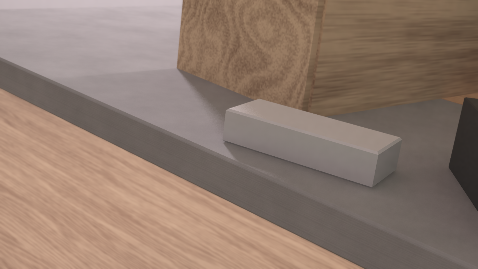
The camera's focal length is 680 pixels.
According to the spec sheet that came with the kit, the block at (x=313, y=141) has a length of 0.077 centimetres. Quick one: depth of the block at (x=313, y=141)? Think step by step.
0.077 centimetres can't be right, so I'll go by the picture.
Physical size ≈ 11.9 cm
Endpoints: (225, 118), (396, 165)
Apparent size = √((396 - 225)² + (165 - 118)²) = 177 px
Depth = focal length × physical size / apparent size = 680 × 11.9 / 177 = 45.7 cm
